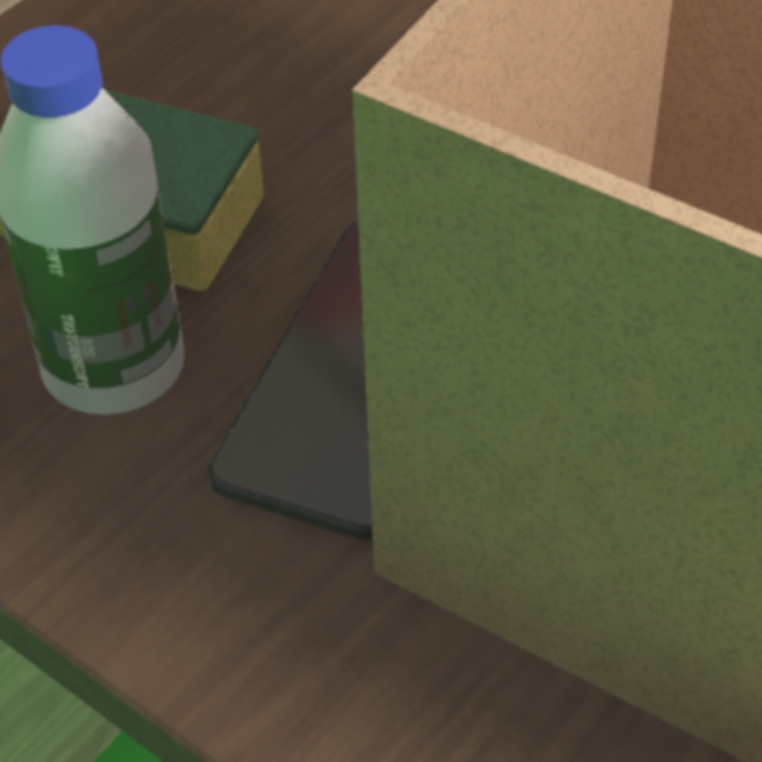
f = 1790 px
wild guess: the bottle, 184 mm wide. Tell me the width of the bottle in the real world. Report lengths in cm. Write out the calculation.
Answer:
Depth: about 61.2 cm
Edge pixels: (5, 239), (158, 200)
Apparent span = sqrt((158 - 5)^2 + (239 - 200)^2) = 158 px
Real span = depth * apparent span / focal length = 61.2 * 158 / 1790 = 5.4 cm
